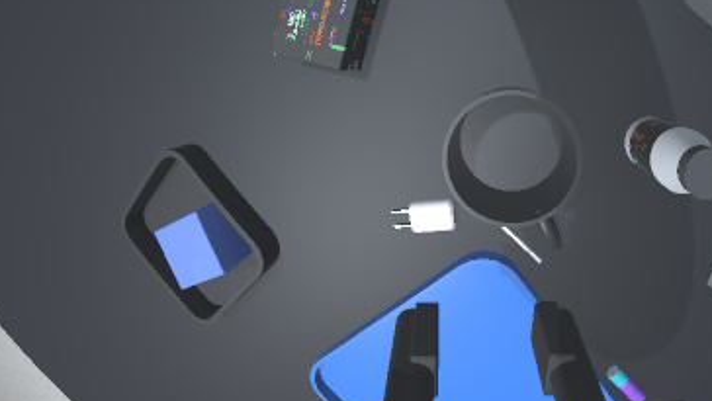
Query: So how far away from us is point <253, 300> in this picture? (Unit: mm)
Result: roughly 469 mm
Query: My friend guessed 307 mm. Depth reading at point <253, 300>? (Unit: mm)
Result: roughly 469 mm
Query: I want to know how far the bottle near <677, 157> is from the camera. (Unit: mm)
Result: roughly 221 mm
